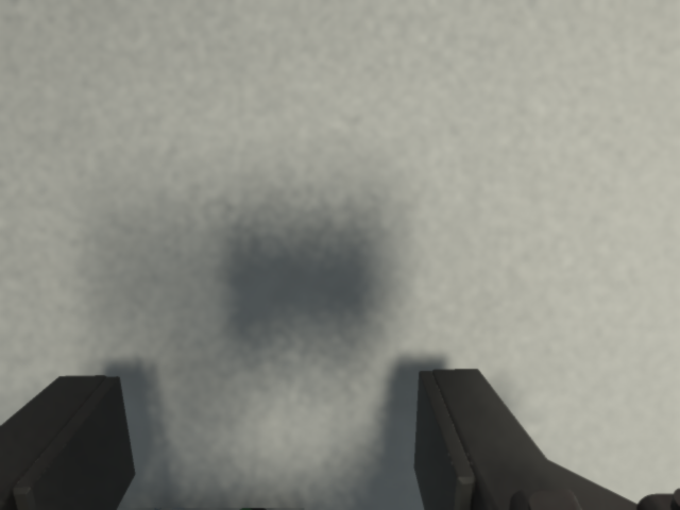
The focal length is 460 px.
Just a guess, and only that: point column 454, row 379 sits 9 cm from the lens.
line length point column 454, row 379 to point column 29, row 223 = 8 cm
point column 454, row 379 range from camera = 7.5 cm
